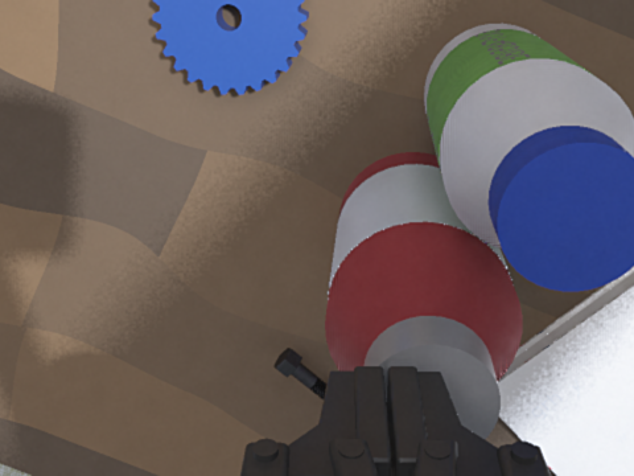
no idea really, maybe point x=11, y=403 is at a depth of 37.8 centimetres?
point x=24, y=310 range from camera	29.7 centimetres
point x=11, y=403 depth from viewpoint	31.4 centimetres
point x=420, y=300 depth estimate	17.9 centimetres
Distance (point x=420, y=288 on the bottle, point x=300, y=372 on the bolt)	11.9 centimetres
